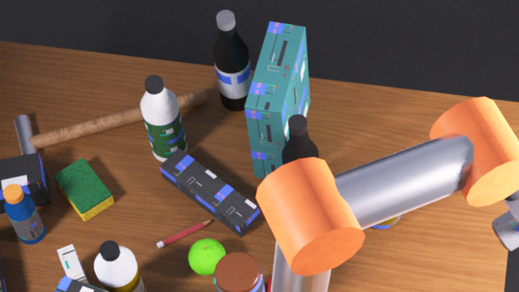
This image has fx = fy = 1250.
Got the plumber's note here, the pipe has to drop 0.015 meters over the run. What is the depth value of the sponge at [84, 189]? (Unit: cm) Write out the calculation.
Actual size ~ 6.3 cm
Edge pixels: (68, 200), (98, 178)
Size in pixels = sqrt((98 - 68)**2 + (200 - 178)**2) = 37 px
Distance from the camera = focal length * actual size / size in pixels = 1250 * 6.3 / 37 = 212.8 cm
